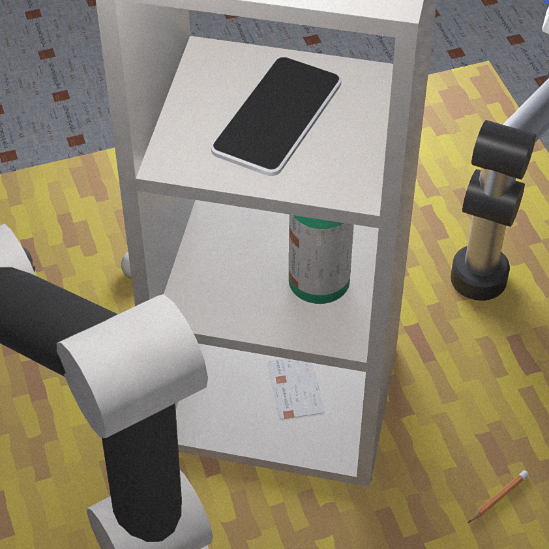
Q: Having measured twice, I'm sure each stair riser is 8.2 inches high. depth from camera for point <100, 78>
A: Roughly 122.1 inches
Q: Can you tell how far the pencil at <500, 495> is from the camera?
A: Roughly 60.8 inches
